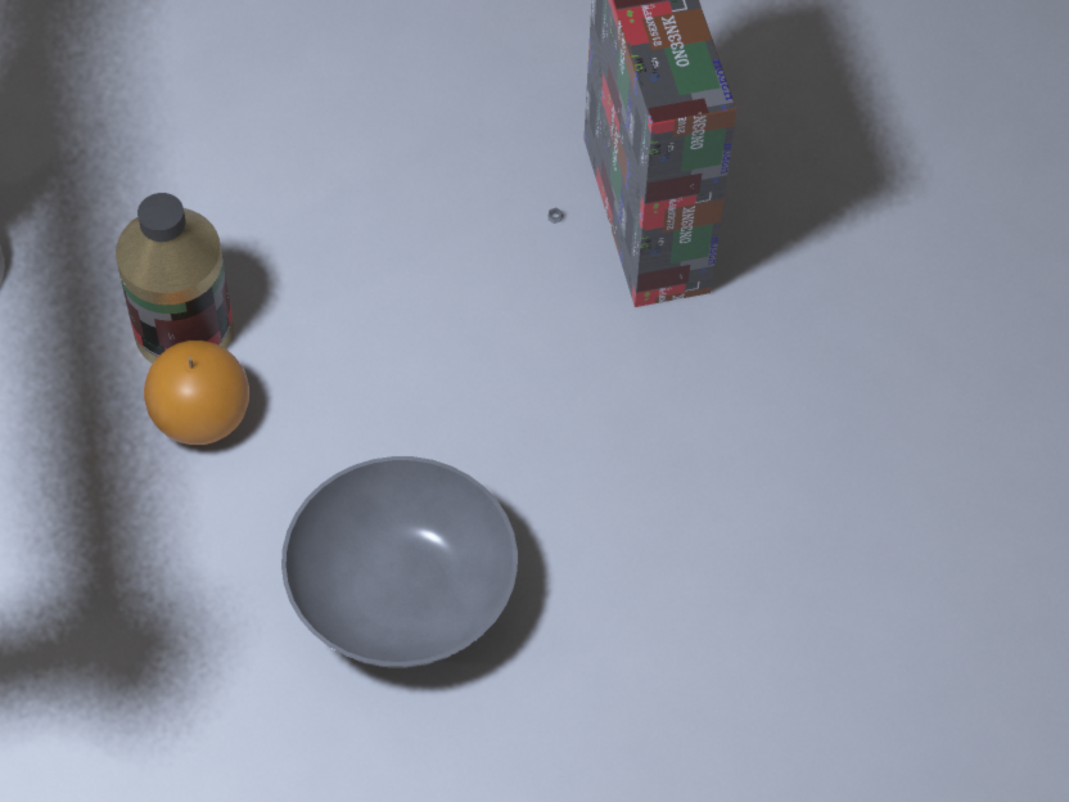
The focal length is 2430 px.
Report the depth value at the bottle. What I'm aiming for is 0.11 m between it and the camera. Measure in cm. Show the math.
Real size ≈ 6.7 cm
Edges: (122, 284), (222, 265)
Apparent size = √((222 - 122)² + (284 - 265)²) = 102 px
Distance = focal length · real size / apparent size = 2430 · 6.7 / 102 = 159.6 cm
